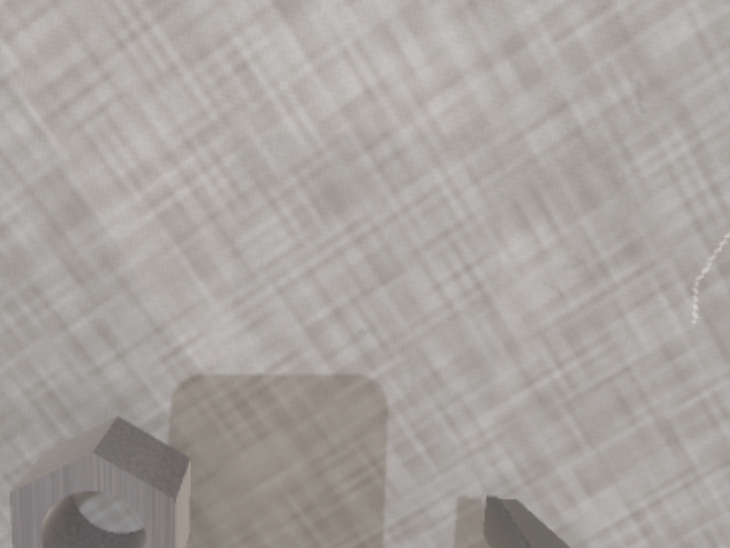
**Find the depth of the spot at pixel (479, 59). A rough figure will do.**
The camera is 4 inches from the spot at pixel (479, 59).

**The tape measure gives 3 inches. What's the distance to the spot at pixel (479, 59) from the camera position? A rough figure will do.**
The camera is 3 inches from the spot at pixel (479, 59).

